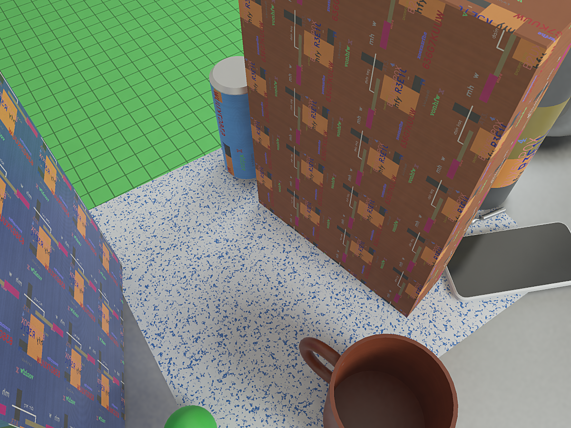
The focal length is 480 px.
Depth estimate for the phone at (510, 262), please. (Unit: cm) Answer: Around 47 centimetres.
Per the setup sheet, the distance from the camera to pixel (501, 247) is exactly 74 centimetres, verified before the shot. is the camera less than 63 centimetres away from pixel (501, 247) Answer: No.
